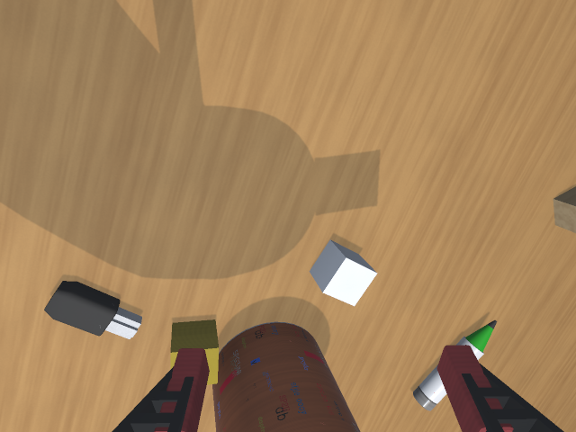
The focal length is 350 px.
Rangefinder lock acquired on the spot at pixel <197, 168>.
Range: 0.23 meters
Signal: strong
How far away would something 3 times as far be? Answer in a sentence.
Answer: Going by the figure you gave, it's 0.69 meters.
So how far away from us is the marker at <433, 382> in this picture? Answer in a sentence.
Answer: The depth at the marker at <433, 382> is 0.348 meters.
